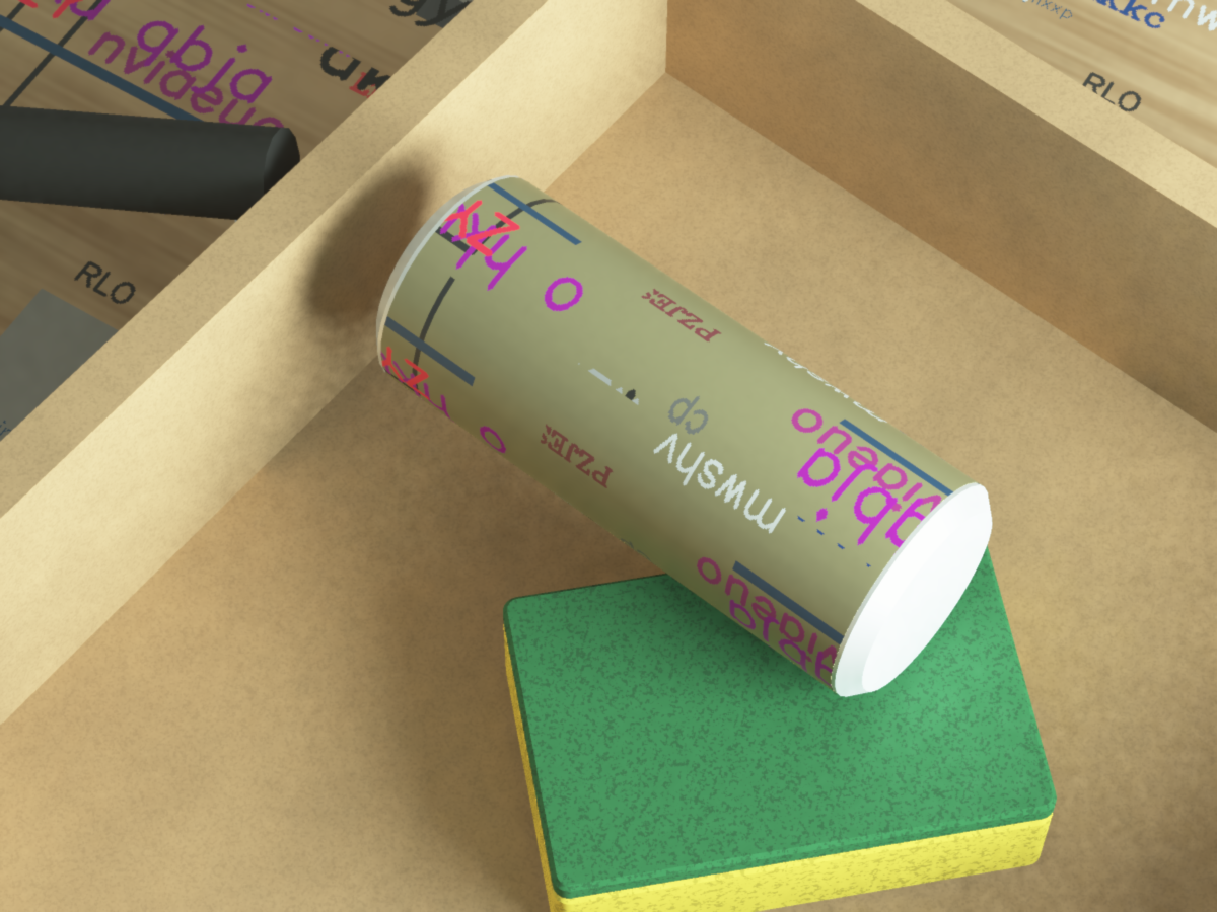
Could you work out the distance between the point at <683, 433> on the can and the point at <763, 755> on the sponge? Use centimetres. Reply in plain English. Somewhere around 7.3 cm.
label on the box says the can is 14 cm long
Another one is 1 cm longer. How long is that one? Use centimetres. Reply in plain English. That would be 15 cm.
